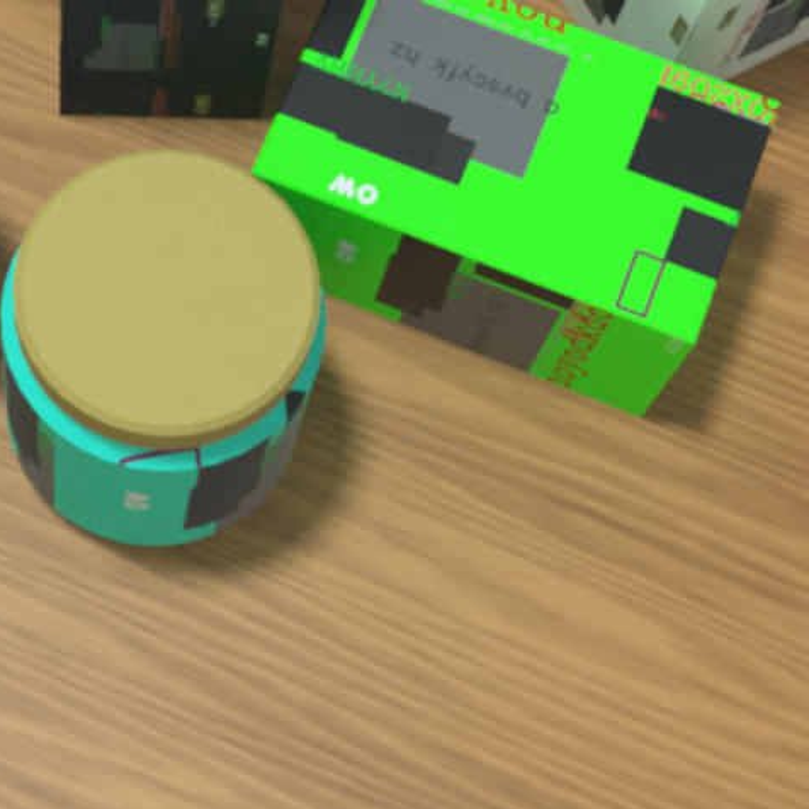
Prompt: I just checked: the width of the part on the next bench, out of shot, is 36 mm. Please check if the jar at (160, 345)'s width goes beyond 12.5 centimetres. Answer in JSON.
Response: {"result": false}

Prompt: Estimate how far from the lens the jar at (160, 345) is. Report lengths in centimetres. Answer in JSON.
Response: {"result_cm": 58.3}

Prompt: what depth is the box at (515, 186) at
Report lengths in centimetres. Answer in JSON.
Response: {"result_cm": 63.6}

